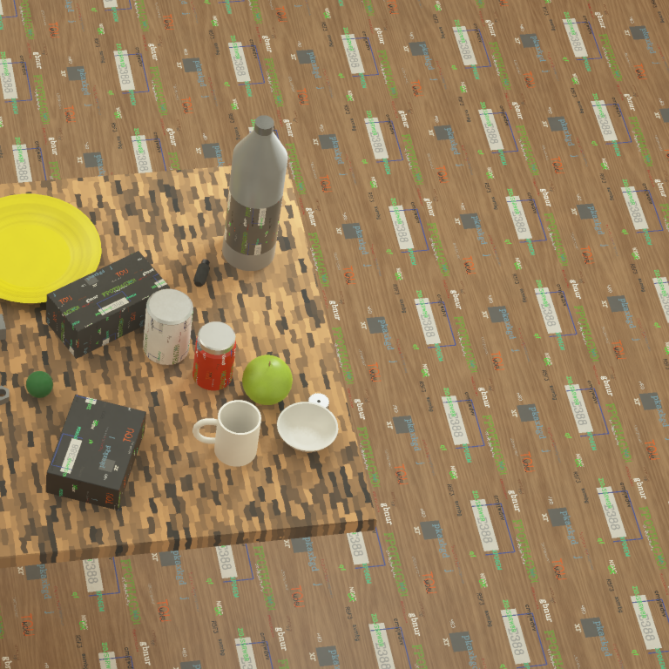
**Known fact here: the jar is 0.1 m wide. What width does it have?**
For the jar, the width is 0.1 m.

